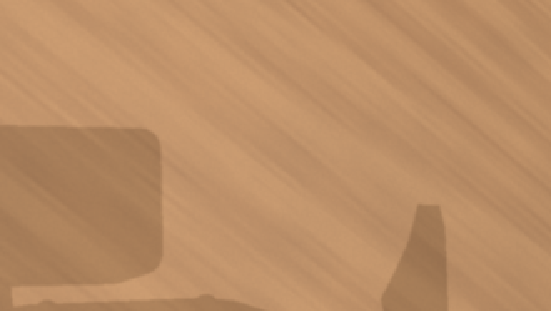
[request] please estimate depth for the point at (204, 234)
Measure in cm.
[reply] Approximately 14.5 cm.
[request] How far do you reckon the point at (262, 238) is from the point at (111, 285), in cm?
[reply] Somewhere around 3.6 cm.
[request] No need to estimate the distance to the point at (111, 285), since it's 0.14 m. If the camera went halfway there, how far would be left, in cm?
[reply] It works out to 7 cm.
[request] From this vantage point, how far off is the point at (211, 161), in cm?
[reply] Depth: 14.8 cm.
